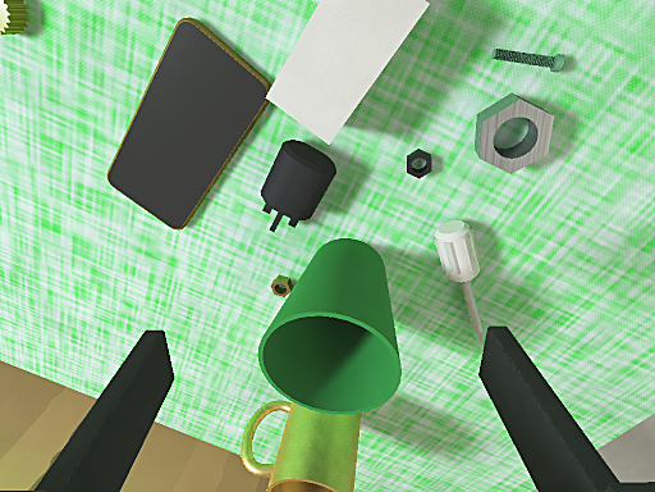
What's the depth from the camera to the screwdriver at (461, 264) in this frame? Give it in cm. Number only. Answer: 27.2
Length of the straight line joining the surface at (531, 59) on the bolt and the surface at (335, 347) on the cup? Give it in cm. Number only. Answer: 22.5
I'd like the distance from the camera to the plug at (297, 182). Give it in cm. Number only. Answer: 25.2
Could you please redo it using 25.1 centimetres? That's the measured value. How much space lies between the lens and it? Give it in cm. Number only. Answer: 25.1
